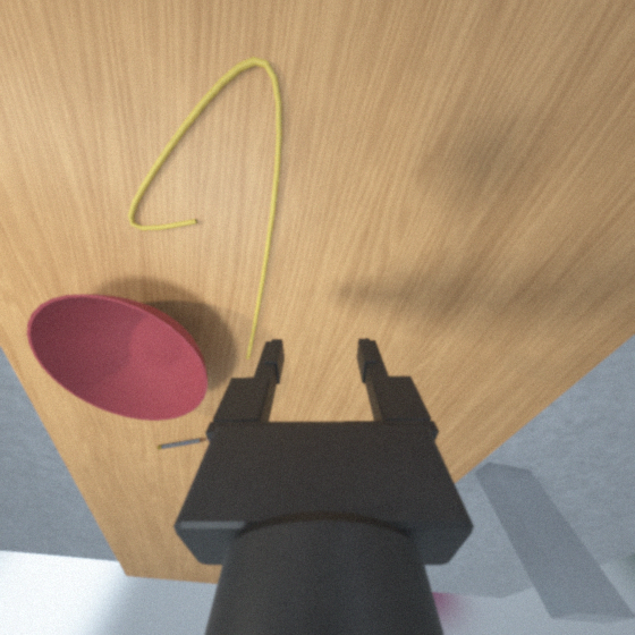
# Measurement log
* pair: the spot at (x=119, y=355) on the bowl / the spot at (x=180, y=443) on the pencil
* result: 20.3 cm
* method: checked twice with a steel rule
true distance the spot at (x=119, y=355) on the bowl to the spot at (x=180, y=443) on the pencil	20.3 cm
